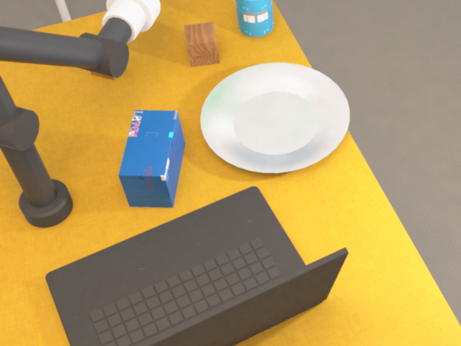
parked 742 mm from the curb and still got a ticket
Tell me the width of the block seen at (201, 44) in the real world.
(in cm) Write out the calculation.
Distance from the camera ≈ 134.5 cm
Endpoints: (187, 46), (216, 42)
Size in the image = √((216 − 187)² + (46 − 42)²) = 29 px
Focal length ≈ 760 px
Real size = distance from the camera × size in the image ÷ focal length = 134.5 × 29 ÷ 760 = 5.1 cm
